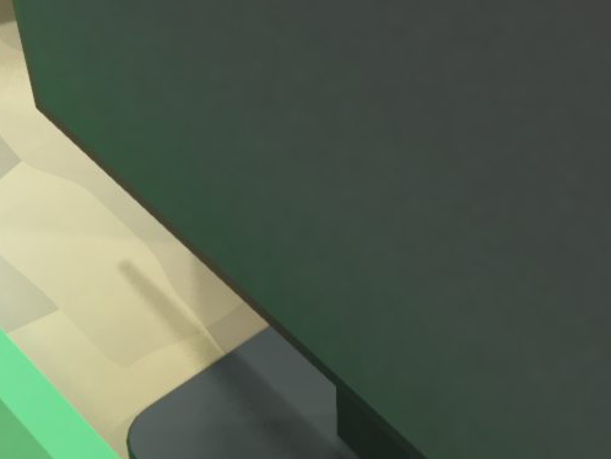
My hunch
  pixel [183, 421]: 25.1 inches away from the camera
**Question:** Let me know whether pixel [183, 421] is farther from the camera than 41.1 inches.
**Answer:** nope

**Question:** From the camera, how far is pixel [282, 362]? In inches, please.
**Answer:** 30.6 inches

